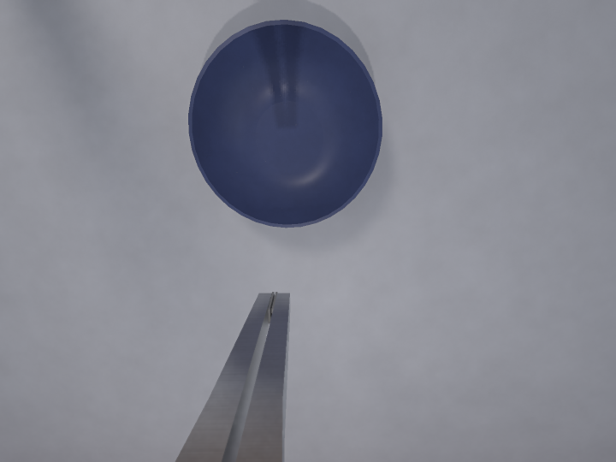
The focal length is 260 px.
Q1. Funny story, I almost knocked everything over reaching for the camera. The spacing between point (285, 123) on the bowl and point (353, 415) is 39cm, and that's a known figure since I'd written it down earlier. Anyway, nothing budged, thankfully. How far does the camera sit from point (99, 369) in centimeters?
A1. 34

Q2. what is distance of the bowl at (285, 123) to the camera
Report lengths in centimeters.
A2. 25.3

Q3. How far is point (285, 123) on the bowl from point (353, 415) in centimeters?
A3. 39

